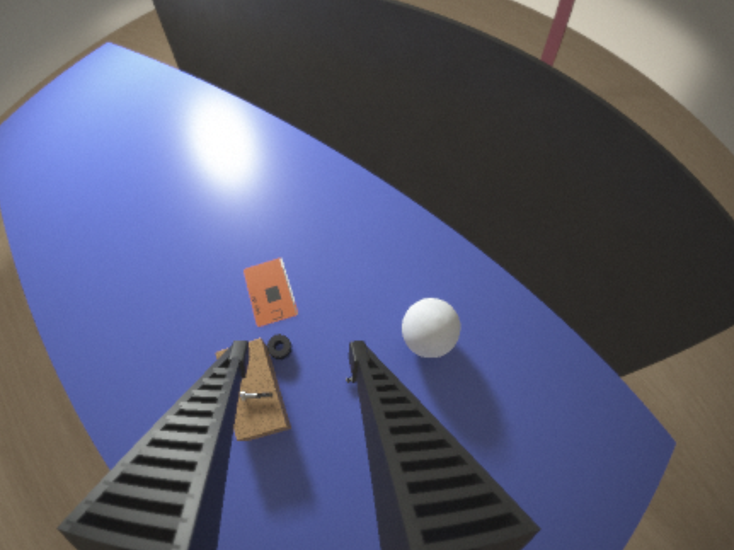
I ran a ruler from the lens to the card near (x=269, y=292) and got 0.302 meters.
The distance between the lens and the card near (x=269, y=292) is 0.302 meters.
